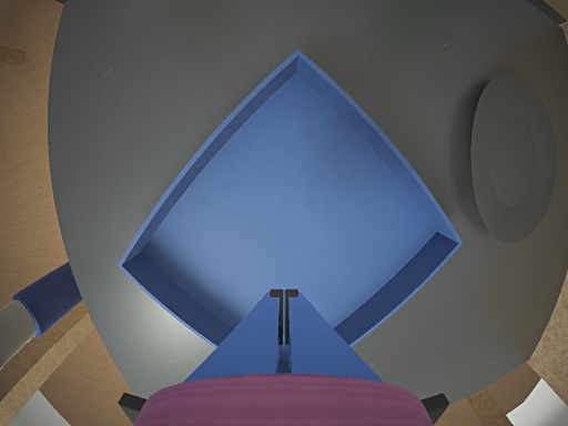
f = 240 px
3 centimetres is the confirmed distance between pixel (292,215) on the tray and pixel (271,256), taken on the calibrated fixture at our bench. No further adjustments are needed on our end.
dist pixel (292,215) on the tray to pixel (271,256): 3 centimetres
